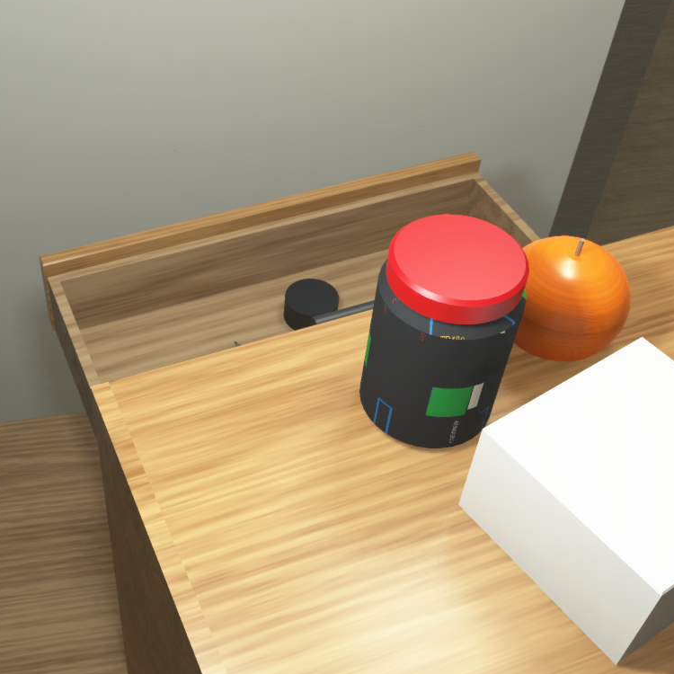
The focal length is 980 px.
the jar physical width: 6.6 centimetres
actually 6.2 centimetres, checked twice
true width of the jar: 6.2 centimetres
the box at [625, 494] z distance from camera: 38.6 centimetres
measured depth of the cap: 74 centimetres
